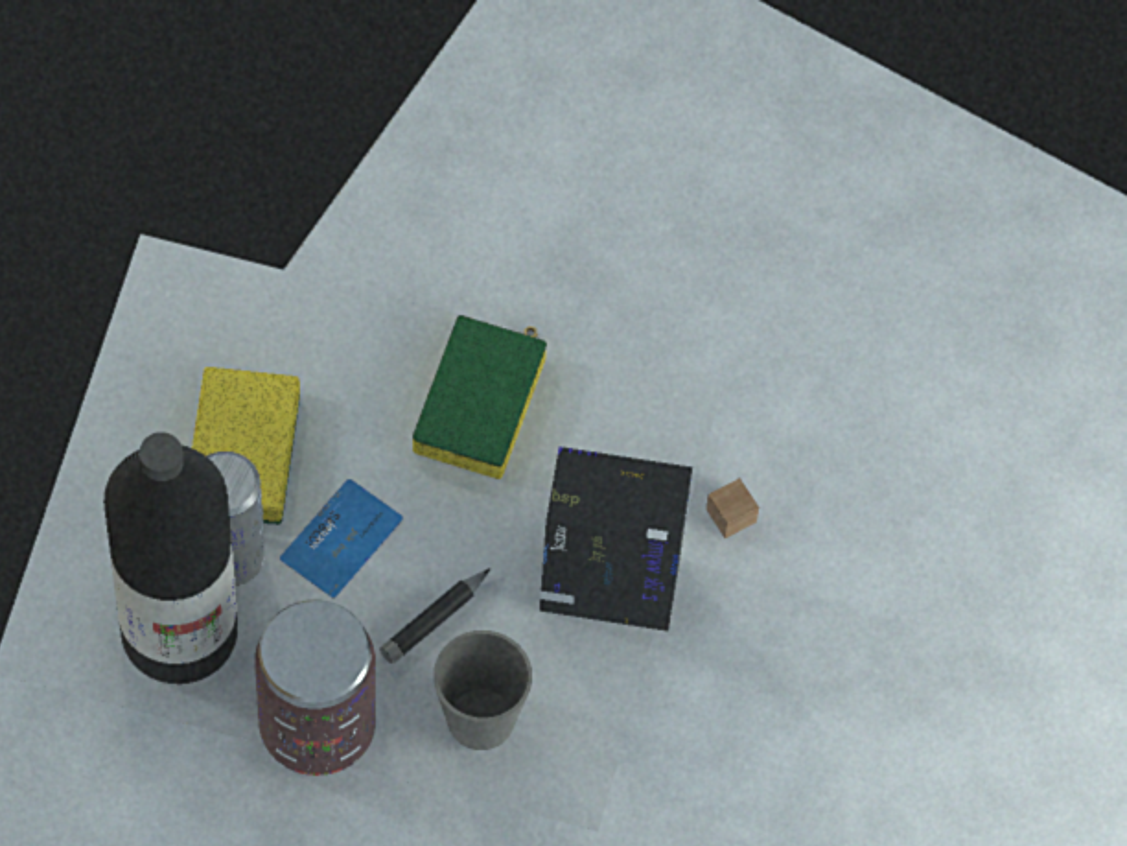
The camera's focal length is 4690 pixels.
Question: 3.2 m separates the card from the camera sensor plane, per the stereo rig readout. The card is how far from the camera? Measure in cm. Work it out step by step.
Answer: Depth = 320.0 cm (as stated)
Answer: 320.0 cm
